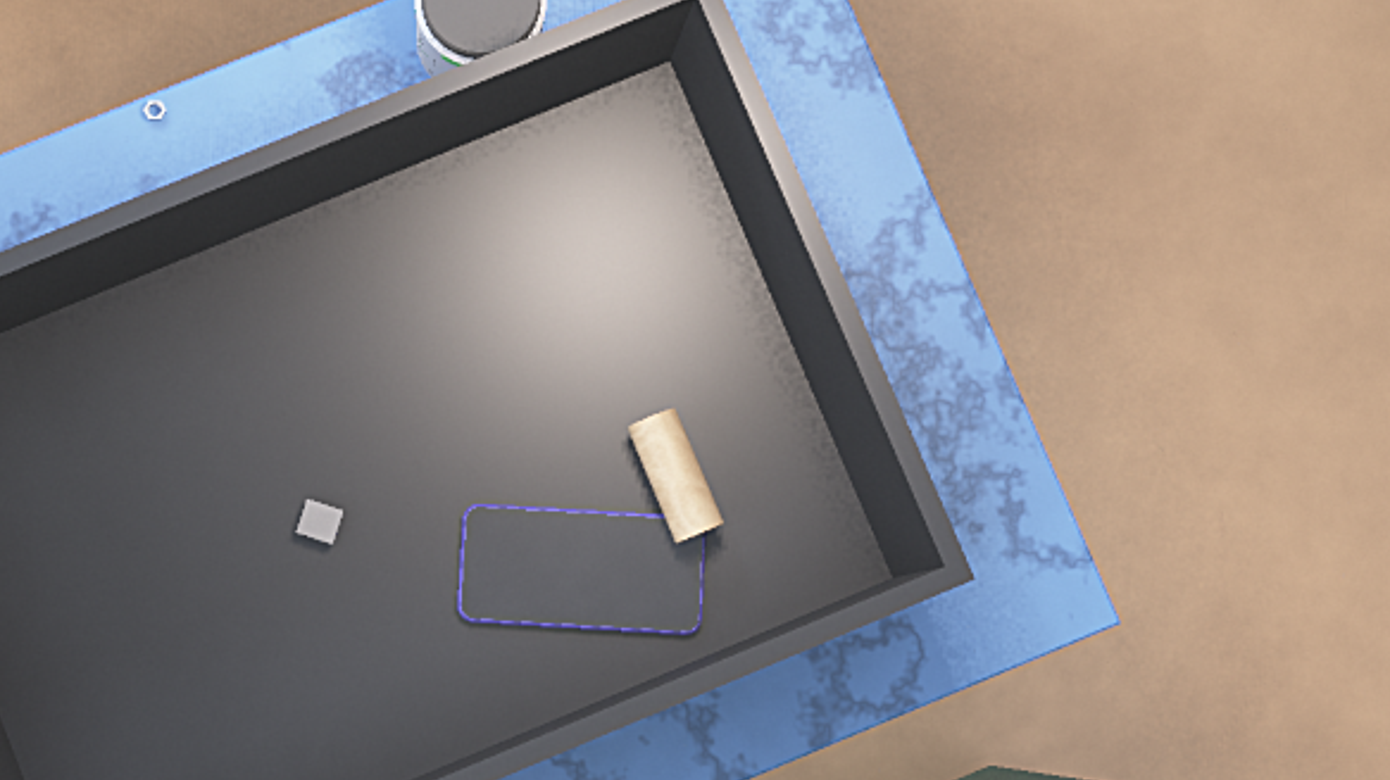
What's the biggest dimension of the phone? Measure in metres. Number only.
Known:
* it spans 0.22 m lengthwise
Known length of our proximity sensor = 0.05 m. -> 0.22
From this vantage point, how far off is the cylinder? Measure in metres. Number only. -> 2.91
